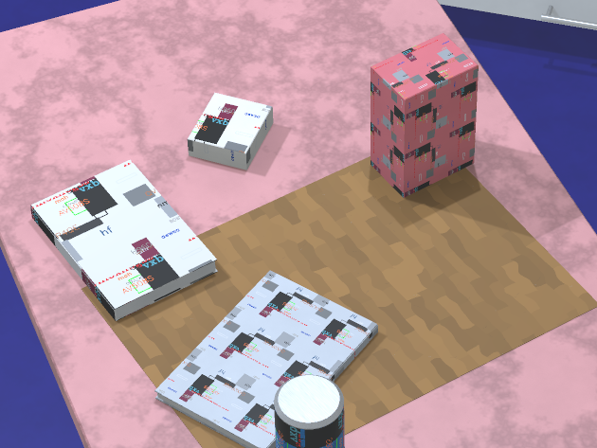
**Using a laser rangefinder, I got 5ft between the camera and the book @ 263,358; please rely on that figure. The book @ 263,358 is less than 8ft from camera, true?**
yes

